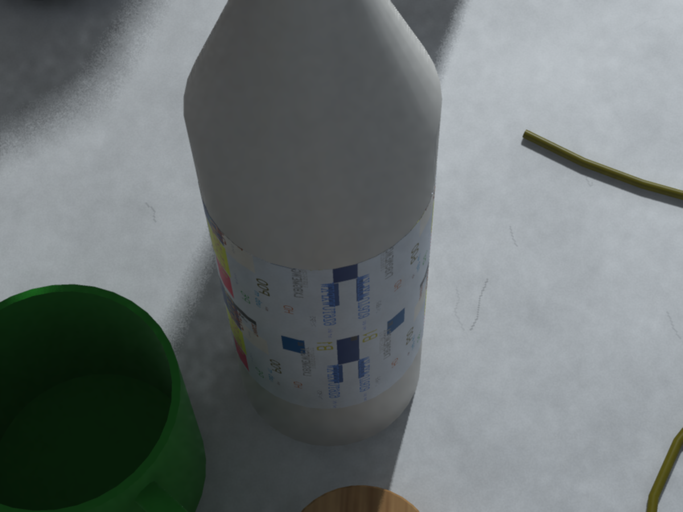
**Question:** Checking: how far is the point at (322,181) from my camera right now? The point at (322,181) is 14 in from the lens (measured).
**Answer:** 14 in.

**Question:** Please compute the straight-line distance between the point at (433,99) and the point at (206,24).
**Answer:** 11 in.

